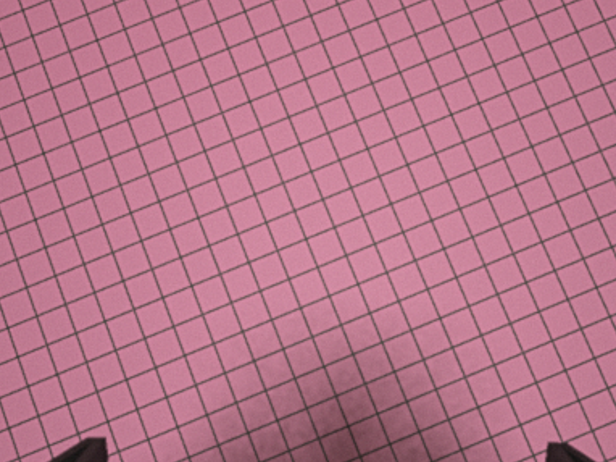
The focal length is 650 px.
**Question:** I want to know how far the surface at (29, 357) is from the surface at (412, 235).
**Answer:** 16.1 centimeters

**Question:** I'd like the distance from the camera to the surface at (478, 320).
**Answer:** 25.2 centimeters

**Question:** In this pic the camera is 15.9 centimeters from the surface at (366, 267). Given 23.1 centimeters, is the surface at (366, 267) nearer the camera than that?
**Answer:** yes

